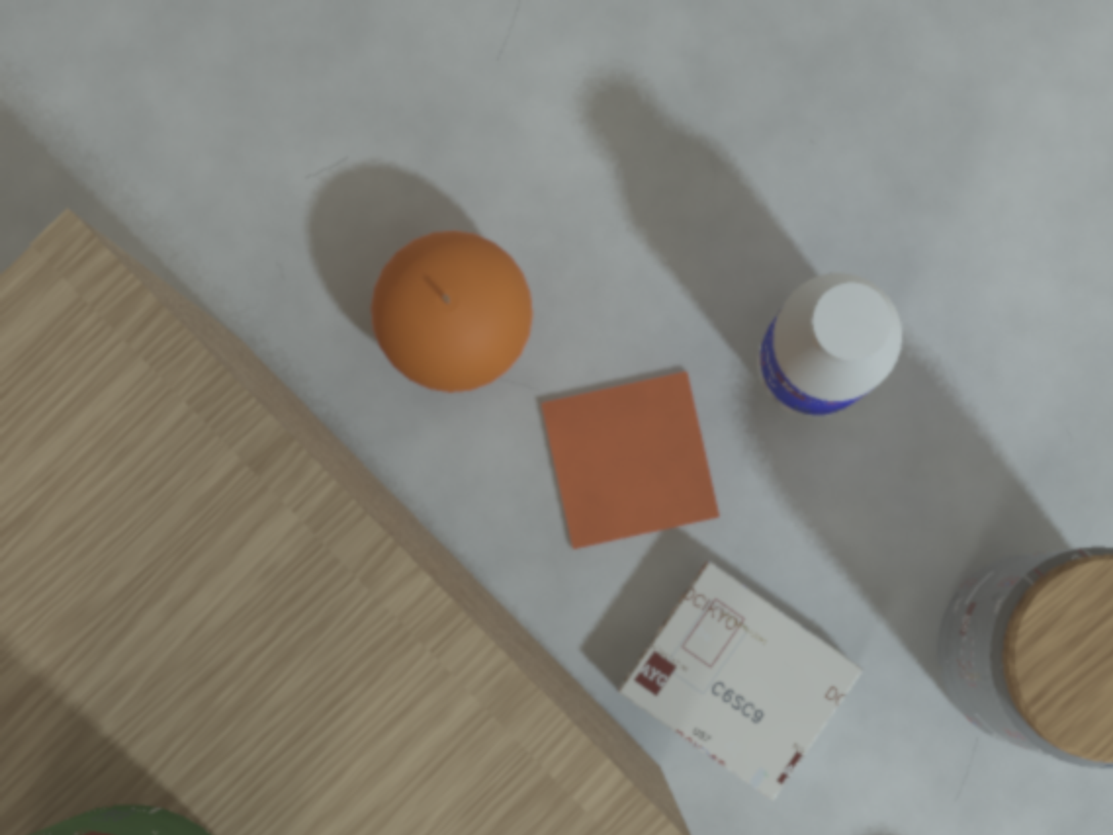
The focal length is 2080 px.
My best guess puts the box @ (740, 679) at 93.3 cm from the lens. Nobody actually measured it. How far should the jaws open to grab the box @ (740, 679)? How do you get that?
Depth: about 89.6 cm
Edge pixels: (661, 625), (816, 734)
Size in the image = sqrt((816 - 661)^2 + (734 - 625)^2) = 189 px
Actual size = depth * size in the image / focal length = 89.6 * 189 / 2080 = 8.1 cm
